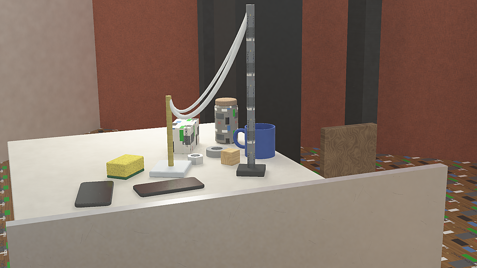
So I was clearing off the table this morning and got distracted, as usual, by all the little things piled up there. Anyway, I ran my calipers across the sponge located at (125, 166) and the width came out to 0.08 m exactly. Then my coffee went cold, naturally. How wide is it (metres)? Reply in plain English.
Measured across, the sponge located at (125, 166) comes to 0.08 m.
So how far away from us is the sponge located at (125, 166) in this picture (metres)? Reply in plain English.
The camera sees the sponge located at (125, 166) at a depth of 1.23 m.
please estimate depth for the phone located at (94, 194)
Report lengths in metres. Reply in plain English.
The camera sees the phone located at (94, 194) at a depth of 1.13 m.
